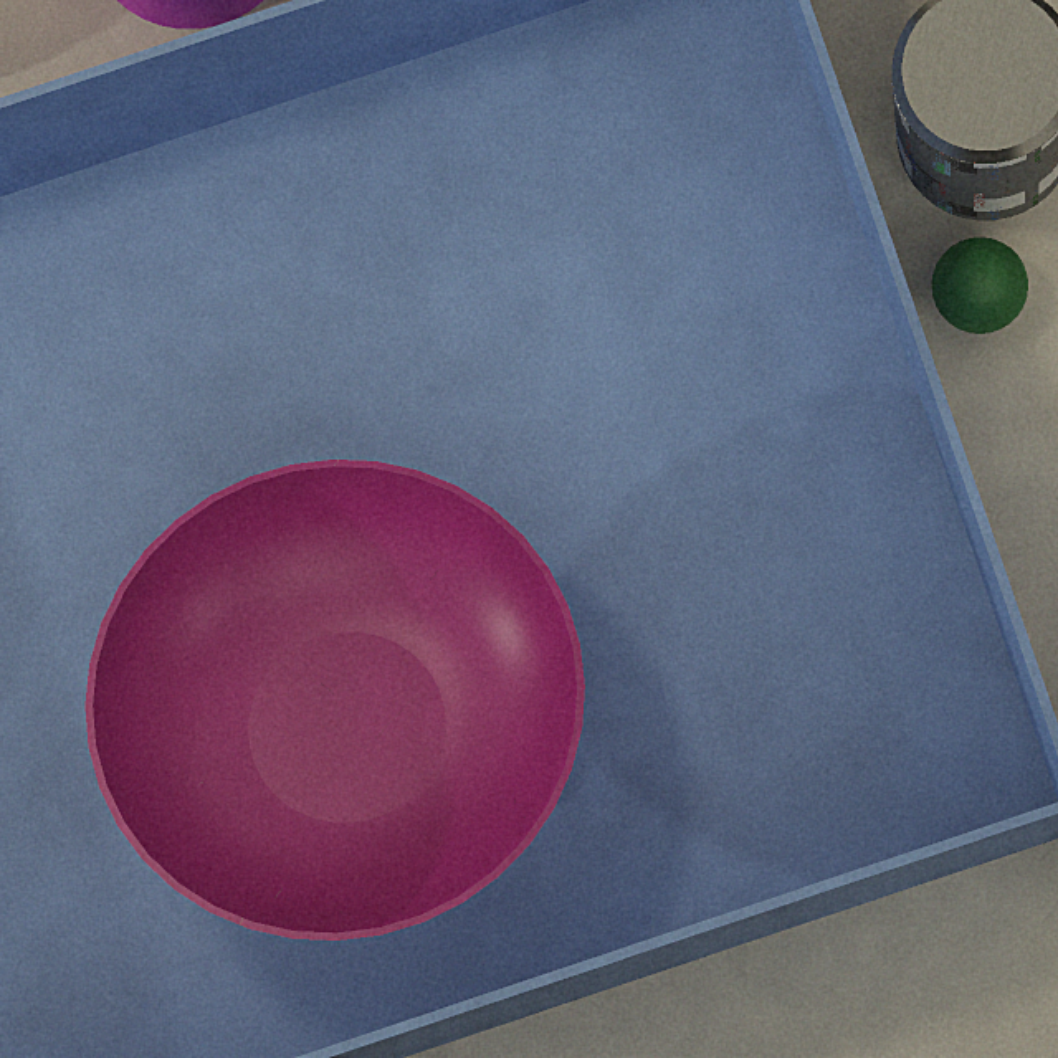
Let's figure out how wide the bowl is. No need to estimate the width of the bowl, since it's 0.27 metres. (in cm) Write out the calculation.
Real size = 27.0 cm (as stated)
So the width is 27.0 cm.
